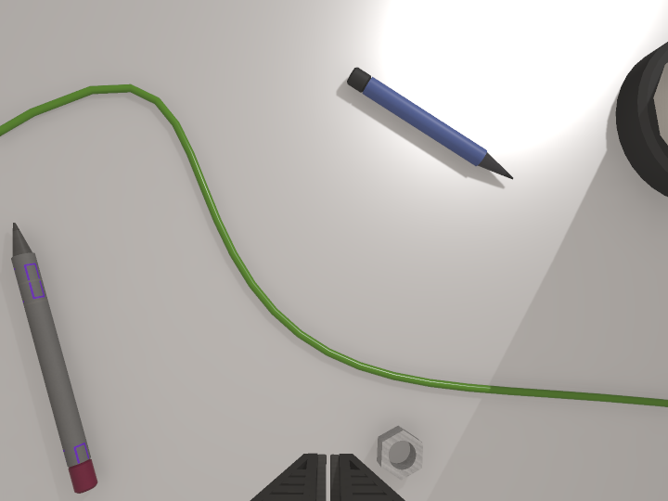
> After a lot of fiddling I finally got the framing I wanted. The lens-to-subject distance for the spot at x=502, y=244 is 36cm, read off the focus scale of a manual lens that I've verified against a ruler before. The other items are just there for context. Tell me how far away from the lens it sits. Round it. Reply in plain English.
Using the given value, 36cm.
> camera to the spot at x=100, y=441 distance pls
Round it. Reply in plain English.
31cm.
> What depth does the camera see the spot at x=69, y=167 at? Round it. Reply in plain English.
The camera is 33cm from the spot at x=69, y=167.
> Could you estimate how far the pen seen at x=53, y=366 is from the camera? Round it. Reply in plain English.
Depth: 30cm.
